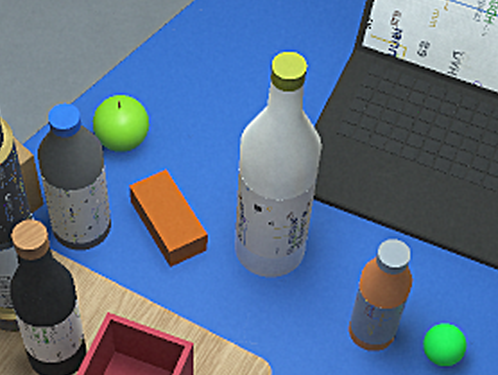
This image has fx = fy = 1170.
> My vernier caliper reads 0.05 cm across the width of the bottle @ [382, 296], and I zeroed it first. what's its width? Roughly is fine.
0.05 cm can't be right. It looks like about 0.05 m.
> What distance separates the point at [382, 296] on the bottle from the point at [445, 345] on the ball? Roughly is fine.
around 0.1 m
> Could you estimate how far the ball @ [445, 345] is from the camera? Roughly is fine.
around 1.16 m
